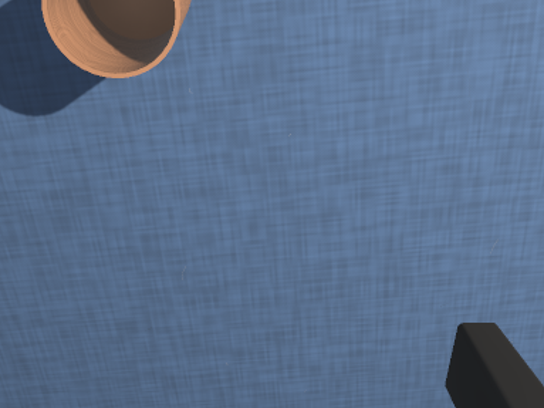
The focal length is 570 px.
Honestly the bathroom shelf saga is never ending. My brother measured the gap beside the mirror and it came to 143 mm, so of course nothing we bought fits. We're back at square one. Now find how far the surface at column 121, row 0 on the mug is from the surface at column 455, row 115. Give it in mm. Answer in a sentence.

They're about 292 mm apart.

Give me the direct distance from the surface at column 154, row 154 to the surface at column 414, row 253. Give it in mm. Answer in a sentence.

My estimate is 265 mm.

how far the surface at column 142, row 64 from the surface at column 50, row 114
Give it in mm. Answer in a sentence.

It comes to 153 mm.

